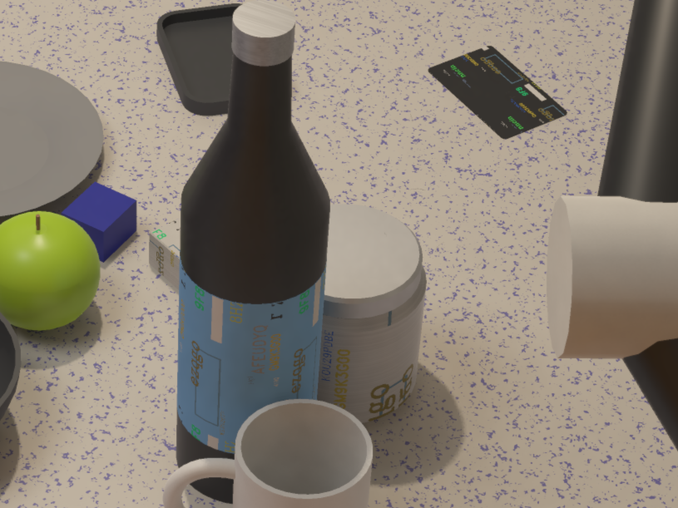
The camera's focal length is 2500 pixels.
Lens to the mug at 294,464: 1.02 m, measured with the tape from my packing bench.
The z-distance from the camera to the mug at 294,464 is 1.02 m.
